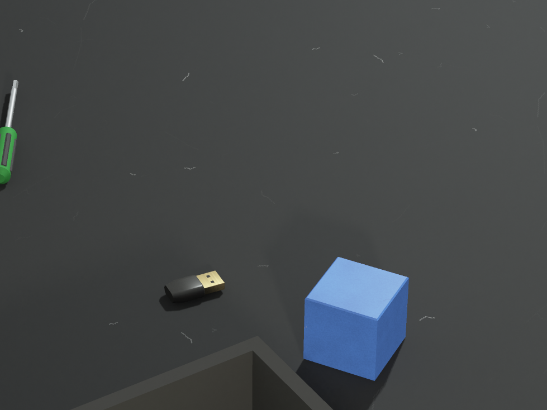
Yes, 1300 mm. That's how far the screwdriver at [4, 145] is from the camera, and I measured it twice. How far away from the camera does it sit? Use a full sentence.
The distance between the lens and the screwdriver at [4, 145] is 1300 mm.
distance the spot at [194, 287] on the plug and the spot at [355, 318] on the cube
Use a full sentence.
Measured in 3D, the distance from the spot at [194, 287] on the plug to the spot at [355, 318] on the cube is 112 mm.
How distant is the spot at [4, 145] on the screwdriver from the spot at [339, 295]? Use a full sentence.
Taking depth into account, the spot at [4, 145] on the screwdriver and the spot at [339, 295] are 267 mm apart.
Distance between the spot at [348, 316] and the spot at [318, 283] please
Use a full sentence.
From the spot at [348, 316] to the spot at [318, 283] it is 29 mm.
